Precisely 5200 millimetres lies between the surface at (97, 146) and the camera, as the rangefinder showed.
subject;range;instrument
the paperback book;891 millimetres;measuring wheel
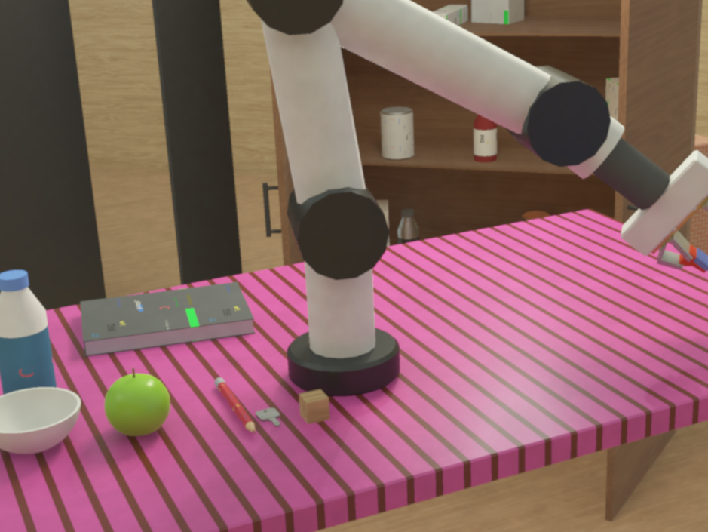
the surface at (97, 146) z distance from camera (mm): 5200
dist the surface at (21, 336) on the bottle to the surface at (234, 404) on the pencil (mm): 233
